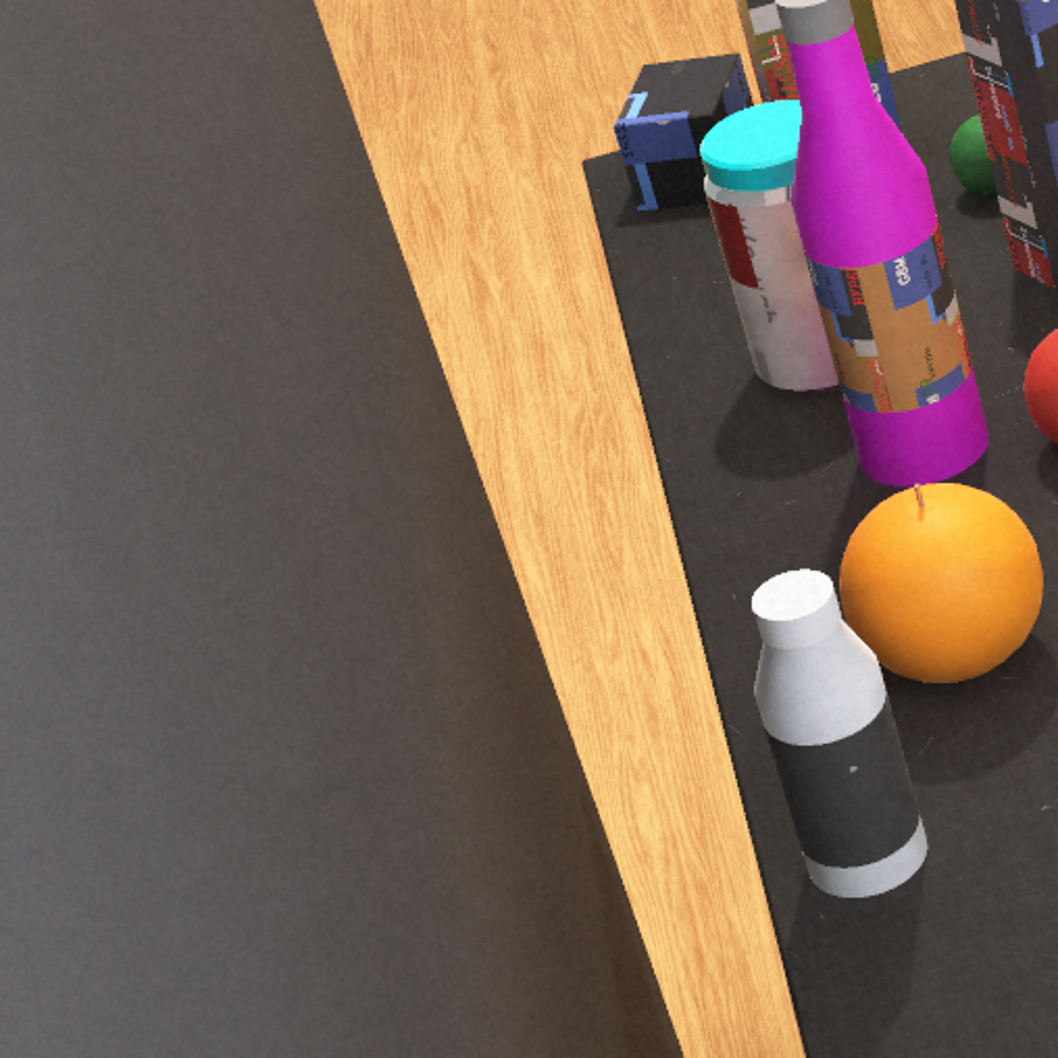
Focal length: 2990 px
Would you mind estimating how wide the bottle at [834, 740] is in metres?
0.046

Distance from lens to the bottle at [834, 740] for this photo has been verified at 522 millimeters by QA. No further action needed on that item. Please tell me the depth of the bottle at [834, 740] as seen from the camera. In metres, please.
0.522

